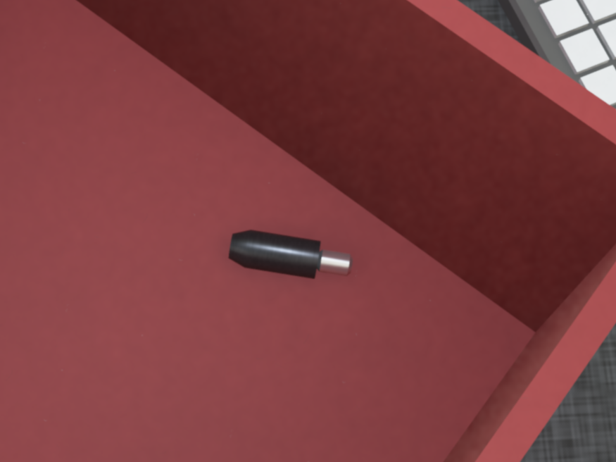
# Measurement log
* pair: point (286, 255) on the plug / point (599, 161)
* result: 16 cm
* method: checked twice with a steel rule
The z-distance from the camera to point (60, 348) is 49 cm.
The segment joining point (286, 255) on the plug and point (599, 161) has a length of 16 cm.
